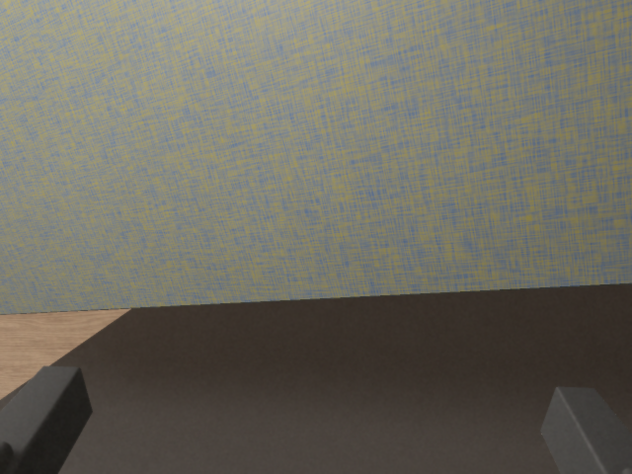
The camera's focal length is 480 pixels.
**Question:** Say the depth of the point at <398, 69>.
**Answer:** 28.5 cm

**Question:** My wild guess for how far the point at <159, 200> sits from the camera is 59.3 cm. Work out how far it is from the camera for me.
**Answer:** 39.4 cm

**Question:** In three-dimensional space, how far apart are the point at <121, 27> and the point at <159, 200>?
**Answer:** 13.2 cm

